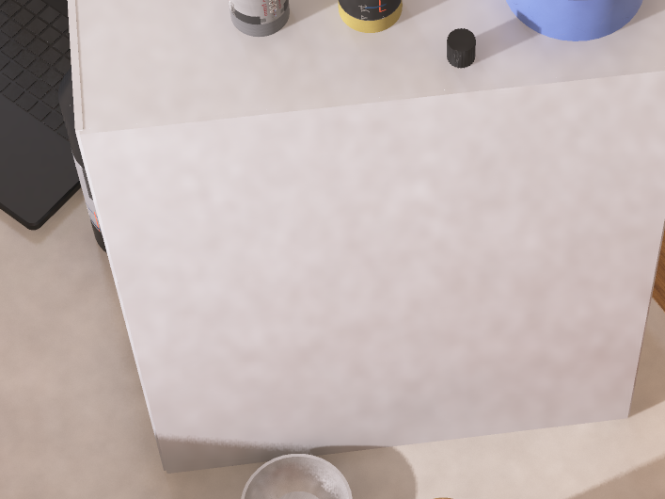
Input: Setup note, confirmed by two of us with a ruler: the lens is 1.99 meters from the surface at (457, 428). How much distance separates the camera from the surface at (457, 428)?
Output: 1.99 meters.
